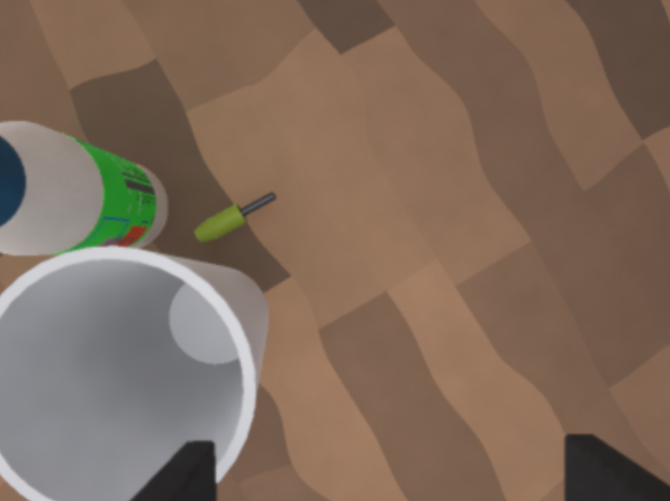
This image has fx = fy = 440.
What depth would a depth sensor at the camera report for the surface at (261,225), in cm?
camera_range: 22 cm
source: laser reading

22

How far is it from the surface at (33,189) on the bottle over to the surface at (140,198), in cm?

5.7

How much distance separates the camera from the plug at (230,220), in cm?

21

